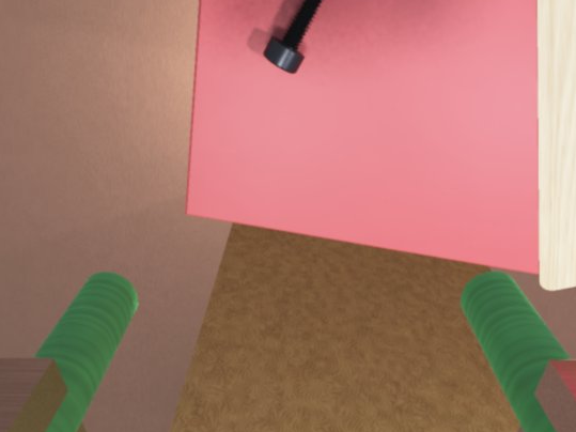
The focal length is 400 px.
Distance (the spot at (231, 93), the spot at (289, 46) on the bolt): 0.051 metres.
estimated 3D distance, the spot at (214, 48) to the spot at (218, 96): 0.029 metres.
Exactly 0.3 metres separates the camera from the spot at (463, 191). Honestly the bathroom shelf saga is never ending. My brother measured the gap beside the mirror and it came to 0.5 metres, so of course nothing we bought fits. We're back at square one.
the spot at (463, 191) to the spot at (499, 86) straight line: 0.077 metres.
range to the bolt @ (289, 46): 0.239 metres.
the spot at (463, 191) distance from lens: 0.3 metres.
